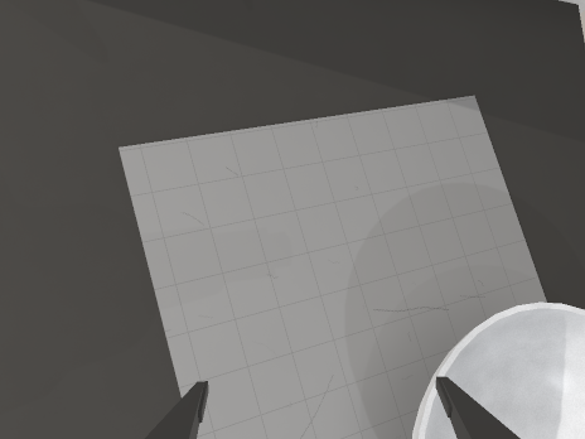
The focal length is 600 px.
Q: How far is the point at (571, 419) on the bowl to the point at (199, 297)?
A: 221 mm
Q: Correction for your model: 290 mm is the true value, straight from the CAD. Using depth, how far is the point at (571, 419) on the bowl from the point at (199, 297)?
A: 290 mm
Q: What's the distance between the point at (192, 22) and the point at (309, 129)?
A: 114 mm
